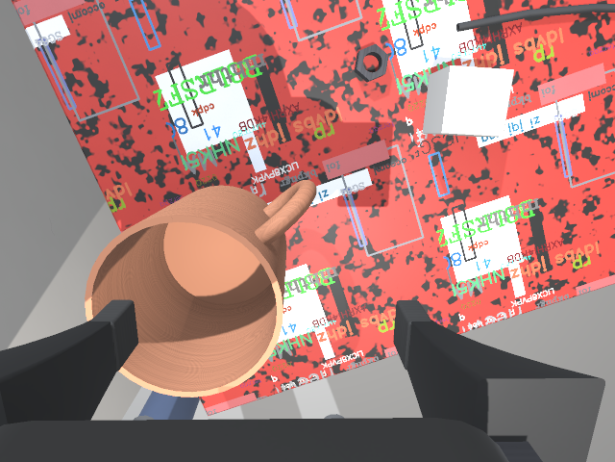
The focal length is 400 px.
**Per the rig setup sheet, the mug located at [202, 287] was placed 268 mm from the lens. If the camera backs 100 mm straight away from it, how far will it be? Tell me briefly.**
That comes to 368 mm.

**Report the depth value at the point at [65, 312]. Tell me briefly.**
Depth: 328 mm.

